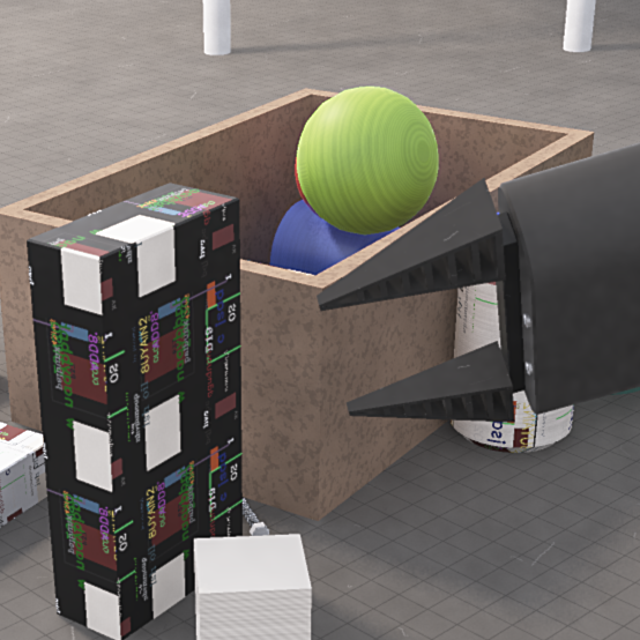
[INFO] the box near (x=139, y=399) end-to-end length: 0.178 m.
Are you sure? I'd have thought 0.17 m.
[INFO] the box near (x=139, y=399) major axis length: 0.178 m.
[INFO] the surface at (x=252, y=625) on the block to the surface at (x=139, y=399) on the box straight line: 0.103 m.
